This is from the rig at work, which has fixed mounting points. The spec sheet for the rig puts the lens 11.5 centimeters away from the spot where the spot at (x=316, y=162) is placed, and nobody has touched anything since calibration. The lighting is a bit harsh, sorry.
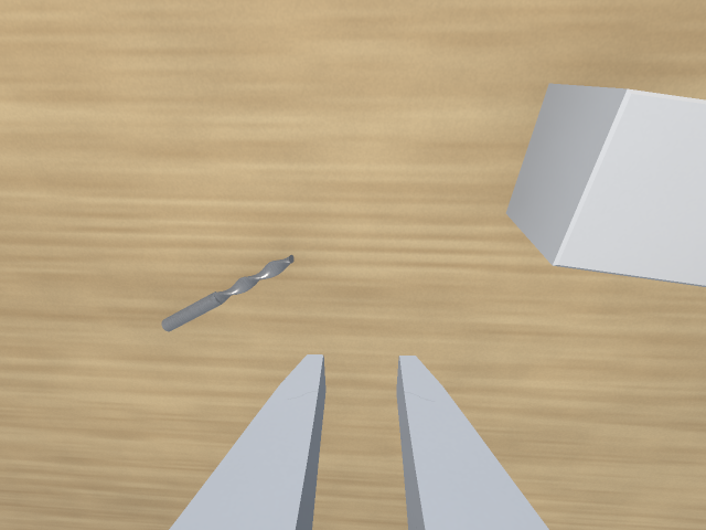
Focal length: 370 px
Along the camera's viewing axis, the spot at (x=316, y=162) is 11.5 centimeters out.
